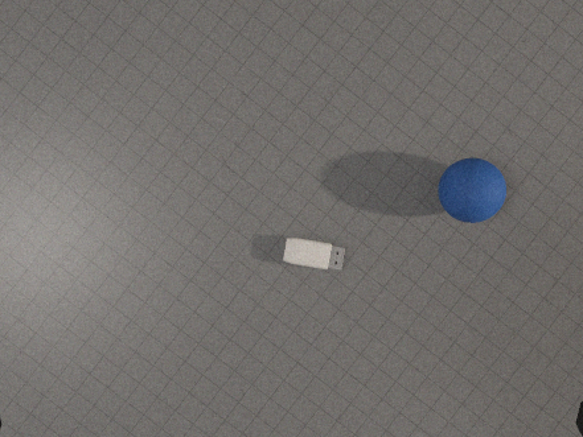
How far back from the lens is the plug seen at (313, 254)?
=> Approximately 14.9 inches.
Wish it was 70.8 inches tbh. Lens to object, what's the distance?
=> Approximately 14.9 inches.
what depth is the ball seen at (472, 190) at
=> Approximately 13.8 inches.
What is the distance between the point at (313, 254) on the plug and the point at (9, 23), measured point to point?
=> Approximately 9.5 inches.
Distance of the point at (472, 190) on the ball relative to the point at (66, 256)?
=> Approximately 10 inches.
